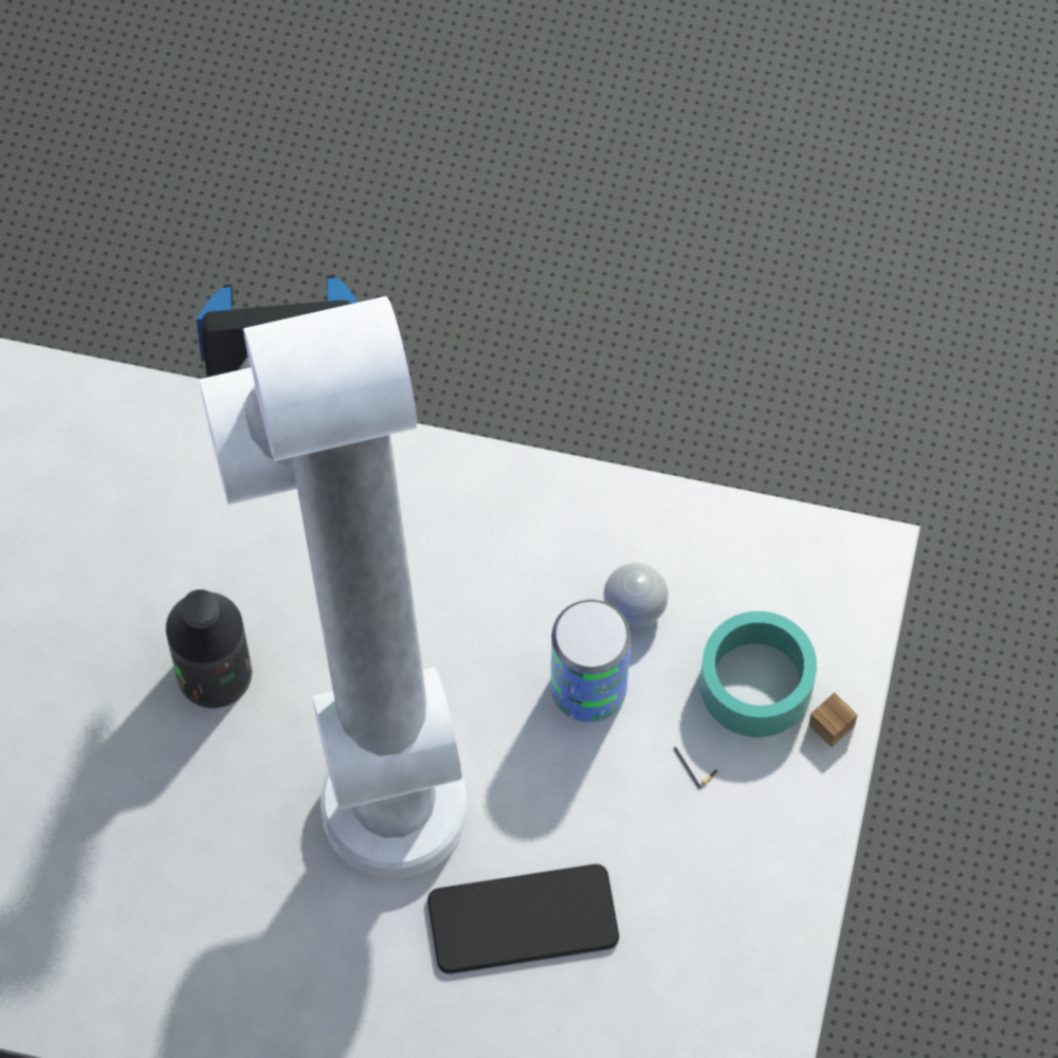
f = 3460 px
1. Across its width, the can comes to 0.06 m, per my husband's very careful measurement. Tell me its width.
0.06 m wide.
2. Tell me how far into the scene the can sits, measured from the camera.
Depth: 2.68 m.
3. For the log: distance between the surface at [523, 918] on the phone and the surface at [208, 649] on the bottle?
I get 0.32 m.
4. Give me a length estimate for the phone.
It's 0.14 m long.
